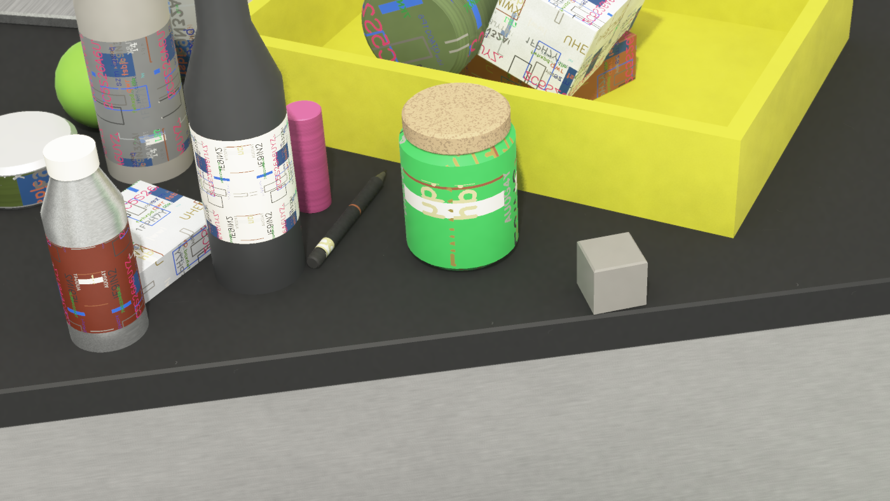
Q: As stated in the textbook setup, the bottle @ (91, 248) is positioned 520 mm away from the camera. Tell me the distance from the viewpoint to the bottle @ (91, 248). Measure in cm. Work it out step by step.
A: Depth ≈ 52.0 cm, as given
So the depth is 52.0 cm.
